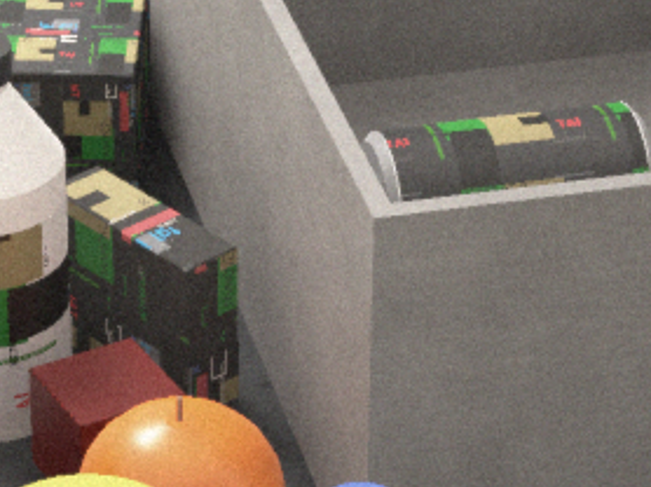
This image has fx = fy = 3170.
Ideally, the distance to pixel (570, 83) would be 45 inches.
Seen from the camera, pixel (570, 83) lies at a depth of 61.4 inches.
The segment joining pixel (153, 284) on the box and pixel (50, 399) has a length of 2.9 inches.
